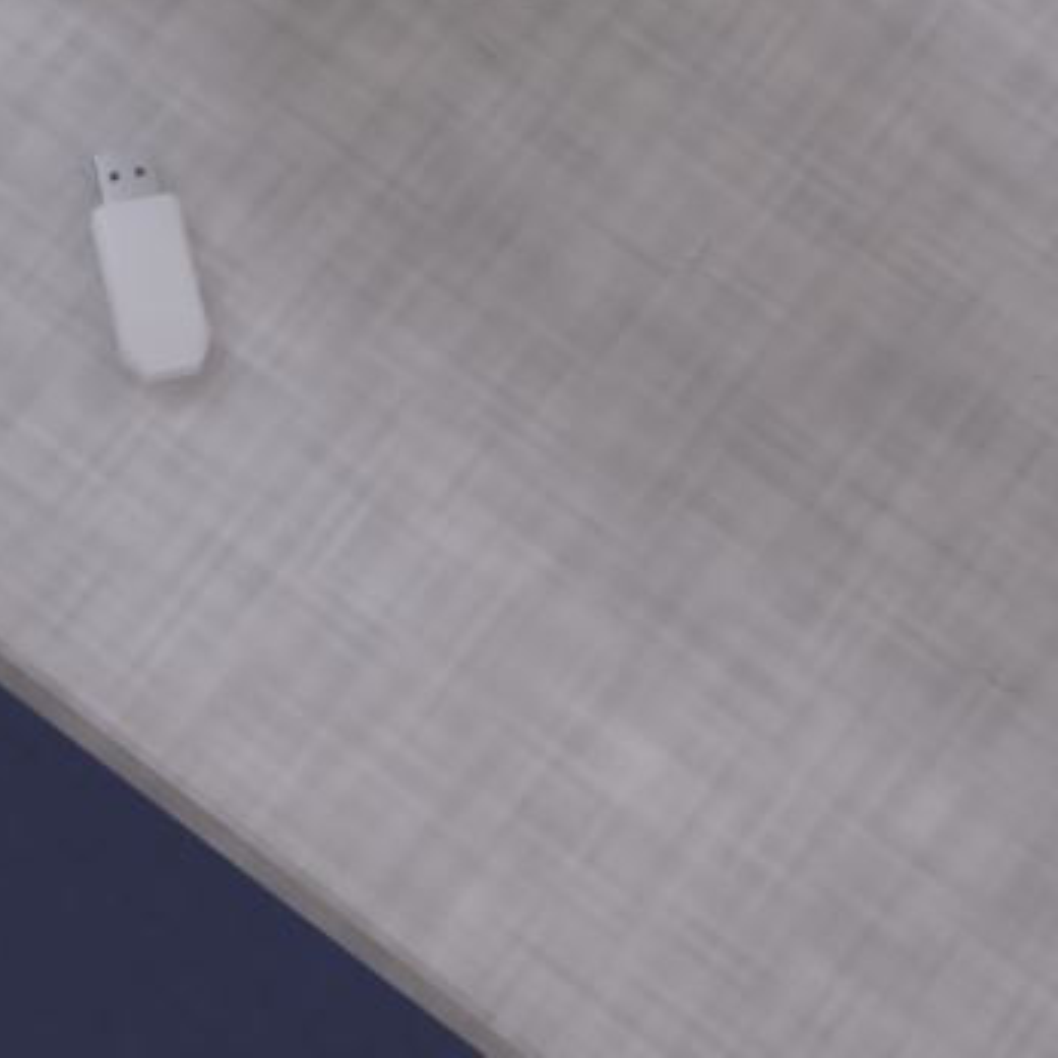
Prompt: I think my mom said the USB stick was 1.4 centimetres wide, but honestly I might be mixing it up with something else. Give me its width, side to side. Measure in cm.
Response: 1.8

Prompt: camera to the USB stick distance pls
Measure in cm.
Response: 73.5

